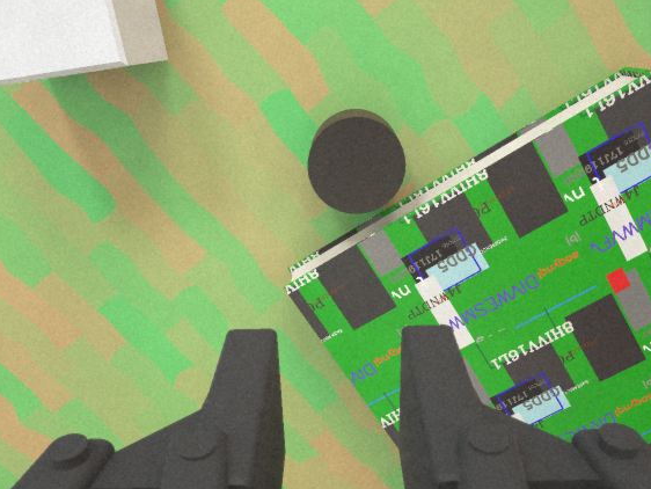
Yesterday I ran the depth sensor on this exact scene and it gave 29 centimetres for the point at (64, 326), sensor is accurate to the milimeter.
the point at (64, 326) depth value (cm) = 29
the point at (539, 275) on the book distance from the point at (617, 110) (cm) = 7.1
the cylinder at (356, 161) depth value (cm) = 23.3
